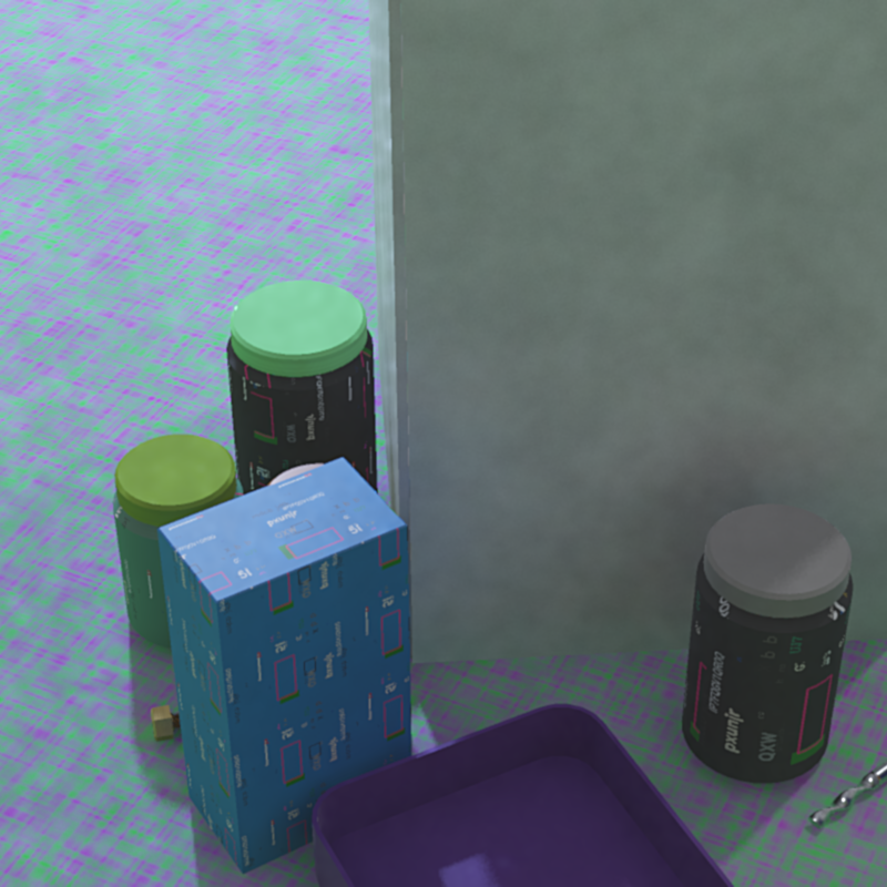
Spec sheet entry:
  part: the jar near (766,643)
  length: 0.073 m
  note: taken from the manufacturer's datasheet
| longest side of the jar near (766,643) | 0.073 m |
